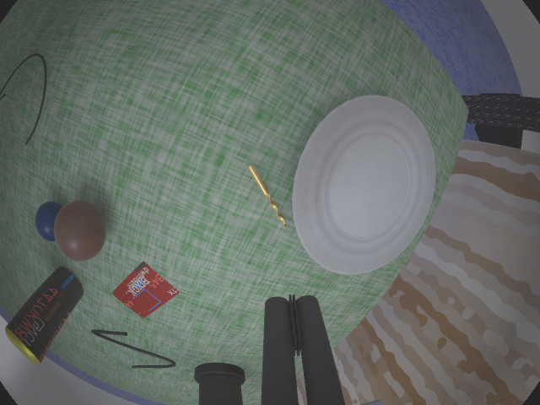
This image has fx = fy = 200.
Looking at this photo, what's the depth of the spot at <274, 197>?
180 mm
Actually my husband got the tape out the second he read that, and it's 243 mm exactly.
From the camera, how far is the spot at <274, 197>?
243 mm
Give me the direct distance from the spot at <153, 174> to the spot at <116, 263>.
156 mm
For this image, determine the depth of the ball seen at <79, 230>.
148 mm
